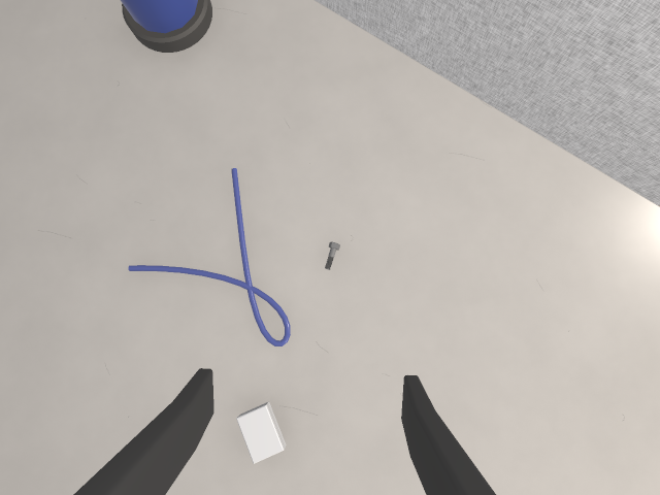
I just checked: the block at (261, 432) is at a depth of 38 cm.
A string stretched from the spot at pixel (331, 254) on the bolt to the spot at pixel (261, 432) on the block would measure 17 cm.
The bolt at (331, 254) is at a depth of 42 cm.
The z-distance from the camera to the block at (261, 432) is 38 cm.
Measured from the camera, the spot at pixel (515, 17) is 70 cm away.
